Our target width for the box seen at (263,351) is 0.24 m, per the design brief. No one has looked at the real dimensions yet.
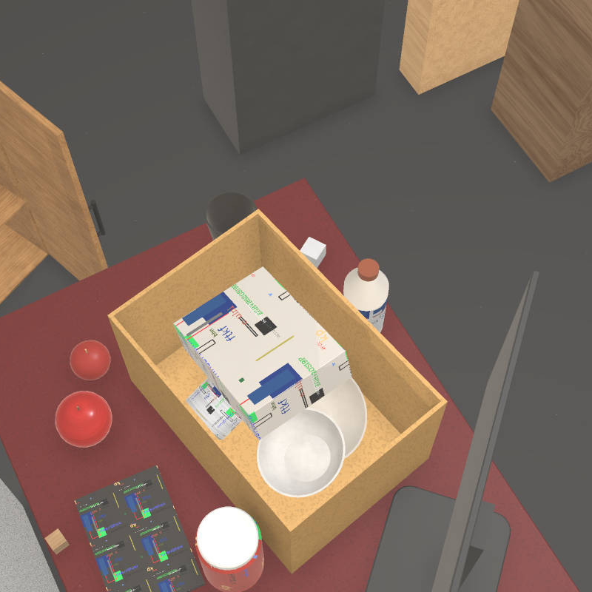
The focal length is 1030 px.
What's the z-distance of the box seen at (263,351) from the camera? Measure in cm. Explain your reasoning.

Real size ≈ 15.8 cm
Endpoints: (216, 387), (308, 313)
Apparent size = √((308 - 216)² + (387 - 313)²) = 118 px
Depth = focal length × real size / apparent size = 1030 × 15.8 / 118 = 137.9 cm
